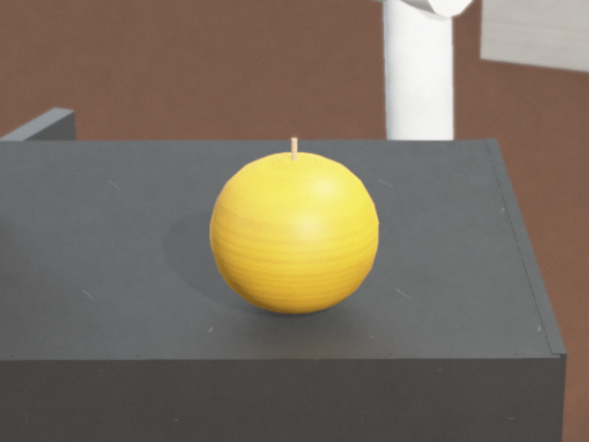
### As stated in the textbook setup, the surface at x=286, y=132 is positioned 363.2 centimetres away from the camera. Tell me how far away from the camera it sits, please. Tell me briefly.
363.2 centimetres.

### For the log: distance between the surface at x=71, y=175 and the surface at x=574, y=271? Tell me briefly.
214.6 centimetres

